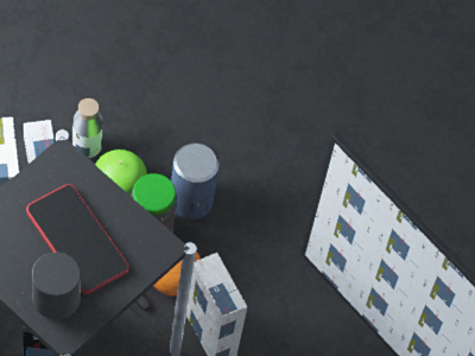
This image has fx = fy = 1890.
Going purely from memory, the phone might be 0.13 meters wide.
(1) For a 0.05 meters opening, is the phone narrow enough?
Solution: no
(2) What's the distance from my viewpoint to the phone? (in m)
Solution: 2.42 meters
